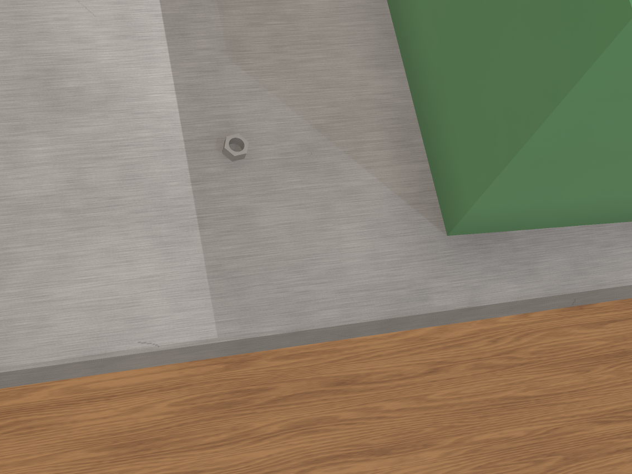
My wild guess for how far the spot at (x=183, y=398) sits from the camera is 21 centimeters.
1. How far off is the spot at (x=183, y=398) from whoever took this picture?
Around 128.3 centimeters.
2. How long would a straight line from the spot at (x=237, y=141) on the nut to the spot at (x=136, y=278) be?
About 10.1 centimeters apart.
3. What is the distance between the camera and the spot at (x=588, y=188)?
67 centimeters, roughly.
